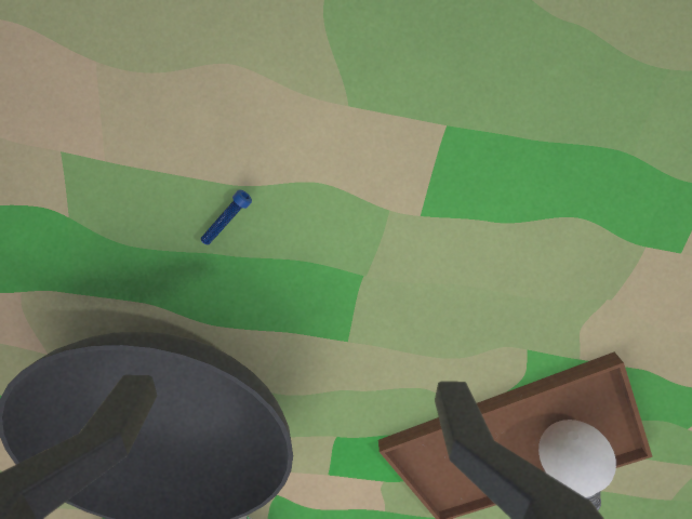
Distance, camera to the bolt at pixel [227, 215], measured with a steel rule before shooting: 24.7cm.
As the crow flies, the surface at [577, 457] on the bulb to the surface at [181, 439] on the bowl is 31.6cm.
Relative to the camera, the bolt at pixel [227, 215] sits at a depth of 24.7cm.
